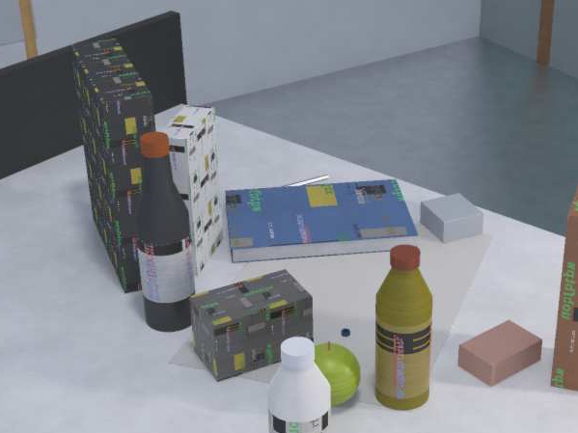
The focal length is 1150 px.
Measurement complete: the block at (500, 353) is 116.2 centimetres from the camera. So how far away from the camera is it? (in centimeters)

116.2 centimetres

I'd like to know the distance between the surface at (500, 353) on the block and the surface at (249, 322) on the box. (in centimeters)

Approximately 25.8 centimetres

